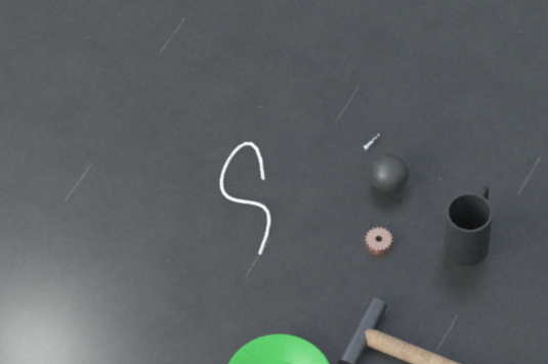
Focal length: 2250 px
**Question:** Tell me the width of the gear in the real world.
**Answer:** 0.04 metres

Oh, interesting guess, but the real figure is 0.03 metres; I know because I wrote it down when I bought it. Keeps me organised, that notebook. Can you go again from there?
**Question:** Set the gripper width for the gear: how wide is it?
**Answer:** 0.03 metres

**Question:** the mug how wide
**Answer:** 0.05 metres

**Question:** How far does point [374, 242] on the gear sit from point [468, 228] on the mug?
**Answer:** 0.11 metres

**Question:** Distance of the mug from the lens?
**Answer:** 2.56 metres

